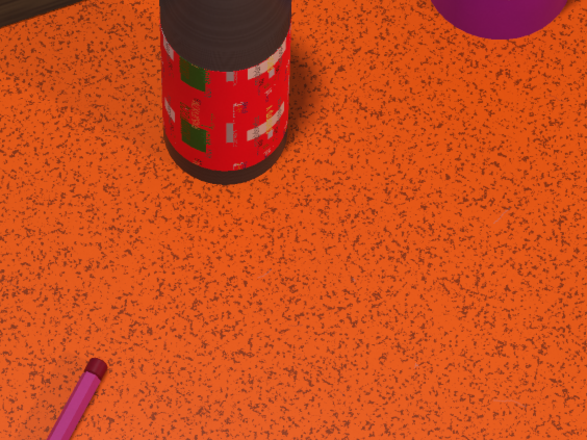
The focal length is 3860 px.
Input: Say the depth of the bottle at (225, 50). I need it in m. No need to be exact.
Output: Measured from the camera, the bottle at (225, 50) is 1.8 m away.
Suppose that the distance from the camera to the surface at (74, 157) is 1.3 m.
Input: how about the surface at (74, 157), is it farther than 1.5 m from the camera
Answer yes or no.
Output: no
